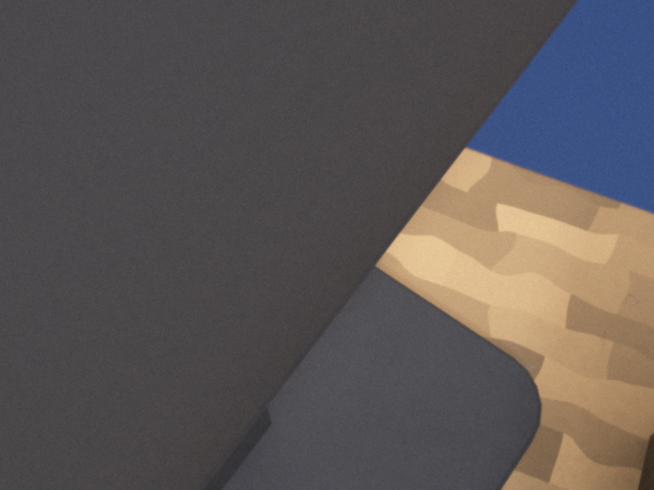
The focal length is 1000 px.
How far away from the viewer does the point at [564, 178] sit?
1173 mm.
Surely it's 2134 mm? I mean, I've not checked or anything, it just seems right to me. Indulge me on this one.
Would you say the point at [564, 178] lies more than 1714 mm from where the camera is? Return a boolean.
False
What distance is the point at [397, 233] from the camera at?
358 mm.
